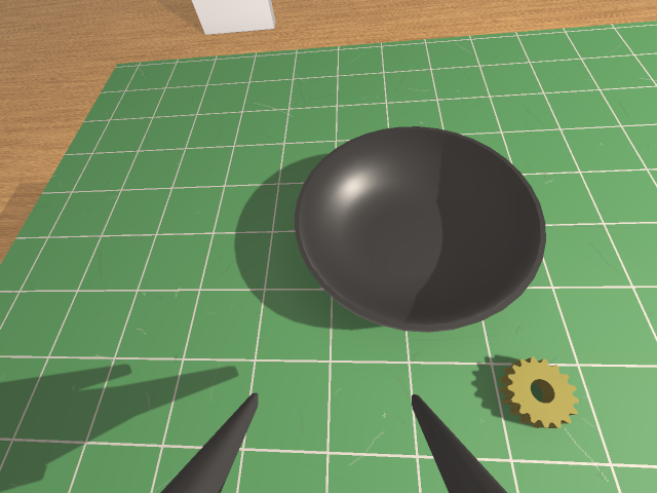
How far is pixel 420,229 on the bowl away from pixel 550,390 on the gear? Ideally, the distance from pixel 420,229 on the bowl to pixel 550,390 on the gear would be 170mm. 127mm
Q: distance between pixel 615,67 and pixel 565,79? 53mm
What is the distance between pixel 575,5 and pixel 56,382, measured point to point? 2419mm
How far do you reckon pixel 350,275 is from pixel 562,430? 149mm
